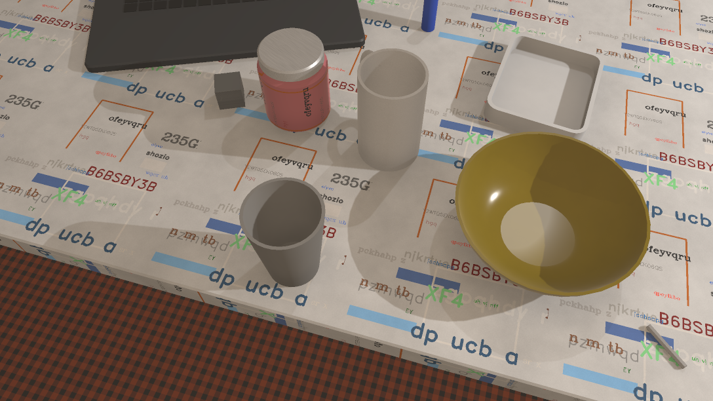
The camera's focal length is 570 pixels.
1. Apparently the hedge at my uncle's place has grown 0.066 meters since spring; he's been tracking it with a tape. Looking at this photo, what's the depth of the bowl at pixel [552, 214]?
0.581 meters
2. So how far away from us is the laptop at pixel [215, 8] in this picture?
0.749 meters
